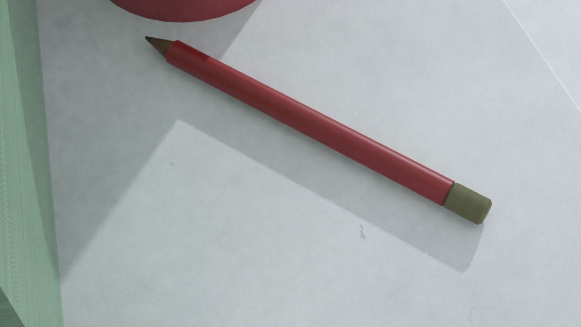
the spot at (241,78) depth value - 0.325 metres.
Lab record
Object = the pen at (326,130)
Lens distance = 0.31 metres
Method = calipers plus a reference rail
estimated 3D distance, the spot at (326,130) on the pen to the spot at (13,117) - 0.108 metres.
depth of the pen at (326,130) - 0.31 metres.
